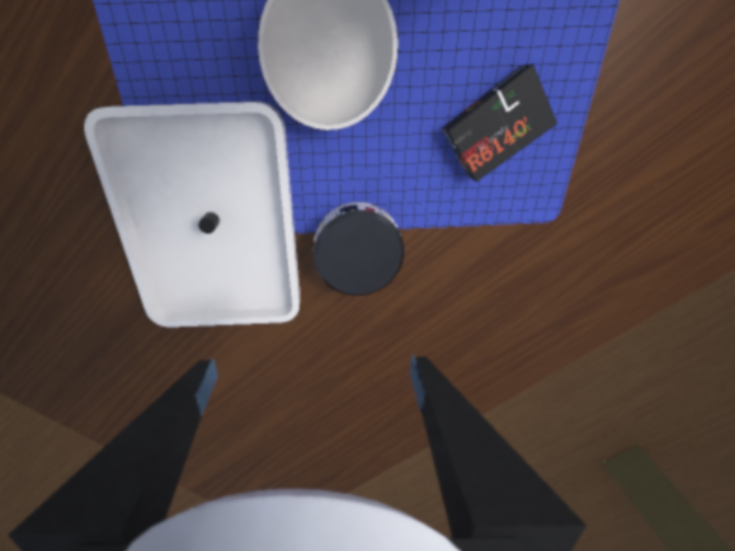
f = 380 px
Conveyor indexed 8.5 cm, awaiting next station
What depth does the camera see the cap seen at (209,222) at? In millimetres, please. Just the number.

334

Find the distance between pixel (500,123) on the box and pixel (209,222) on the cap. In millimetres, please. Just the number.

259

